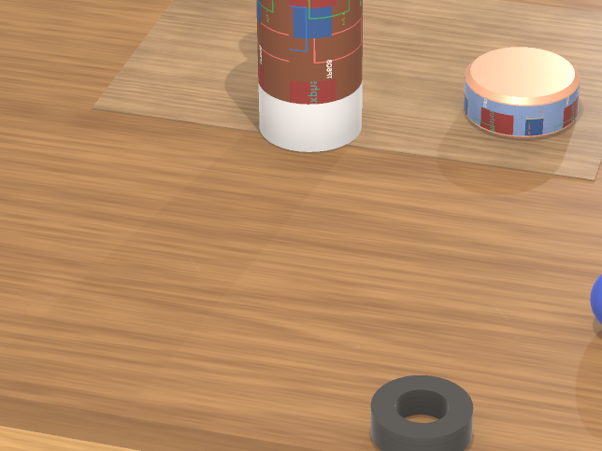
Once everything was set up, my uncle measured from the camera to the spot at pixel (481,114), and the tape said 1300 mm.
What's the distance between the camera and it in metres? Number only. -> 1.3
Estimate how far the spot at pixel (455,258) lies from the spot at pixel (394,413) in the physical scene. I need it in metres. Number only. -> 0.17
